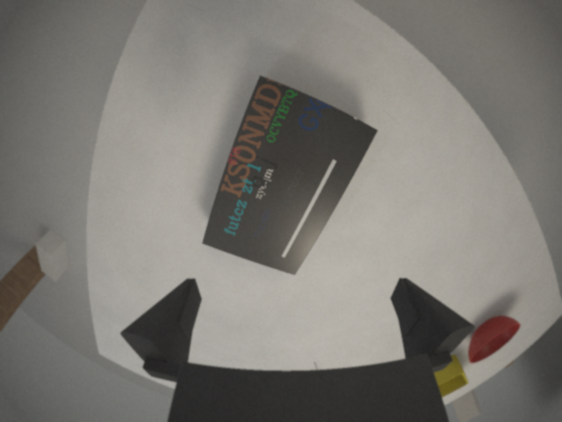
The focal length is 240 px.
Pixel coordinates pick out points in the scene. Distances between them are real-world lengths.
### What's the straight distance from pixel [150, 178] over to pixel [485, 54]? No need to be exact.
160 centimeters

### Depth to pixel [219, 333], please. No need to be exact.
31 centimeters

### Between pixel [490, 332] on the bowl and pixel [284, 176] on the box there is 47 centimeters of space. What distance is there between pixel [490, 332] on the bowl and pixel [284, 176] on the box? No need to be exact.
47 centimeters

